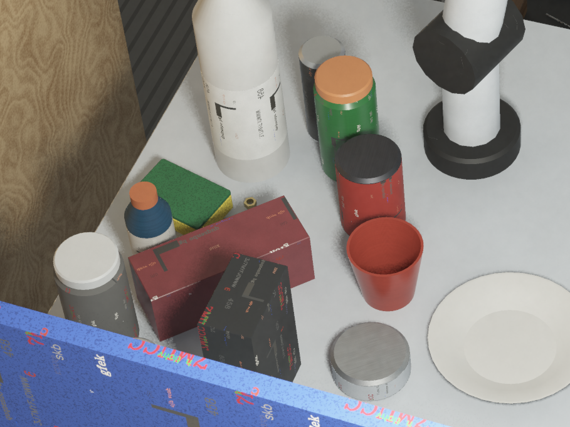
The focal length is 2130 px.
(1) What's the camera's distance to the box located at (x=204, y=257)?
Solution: 2.31m or so.
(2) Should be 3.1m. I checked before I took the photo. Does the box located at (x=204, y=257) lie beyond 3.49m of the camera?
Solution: No
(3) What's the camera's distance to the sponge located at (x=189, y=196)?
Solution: That's 3.26m.
